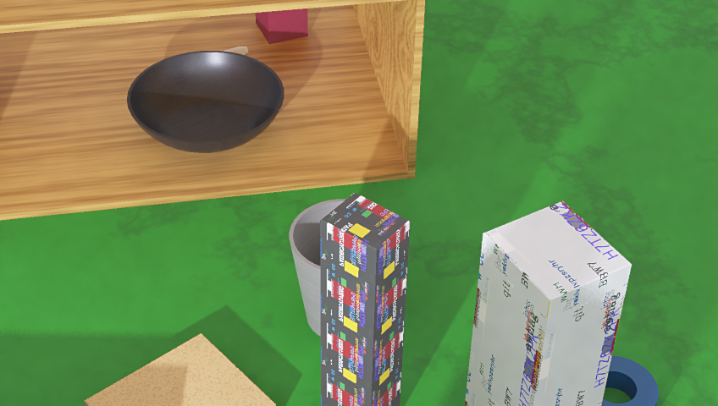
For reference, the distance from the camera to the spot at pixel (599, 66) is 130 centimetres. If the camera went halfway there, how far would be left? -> 65 centimetres.
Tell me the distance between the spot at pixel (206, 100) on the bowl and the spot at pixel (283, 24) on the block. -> ~13 centimetres.
